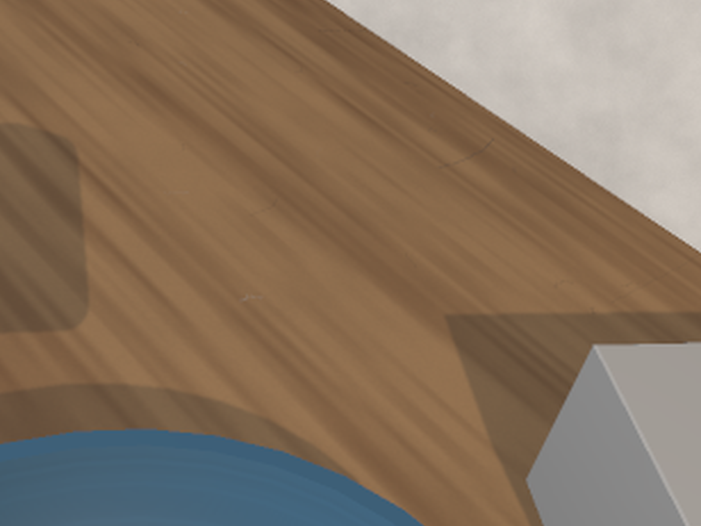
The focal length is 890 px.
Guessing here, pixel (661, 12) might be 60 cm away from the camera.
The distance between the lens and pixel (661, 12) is 52 cm.
